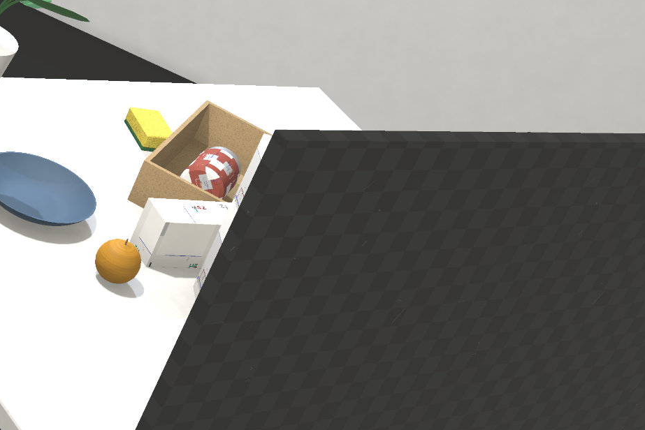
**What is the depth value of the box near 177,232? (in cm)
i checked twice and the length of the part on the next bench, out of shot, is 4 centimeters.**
260 centimeters

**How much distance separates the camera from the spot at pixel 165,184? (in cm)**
273 centimeters

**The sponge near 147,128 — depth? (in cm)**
292 centimeters

